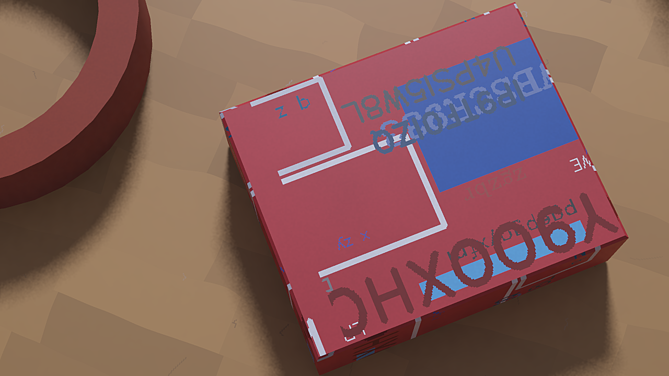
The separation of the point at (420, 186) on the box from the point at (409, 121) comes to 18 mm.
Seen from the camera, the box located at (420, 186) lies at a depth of 309 mm.
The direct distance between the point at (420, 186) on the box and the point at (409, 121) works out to 18 mm.
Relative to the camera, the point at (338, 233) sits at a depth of 306 mm.
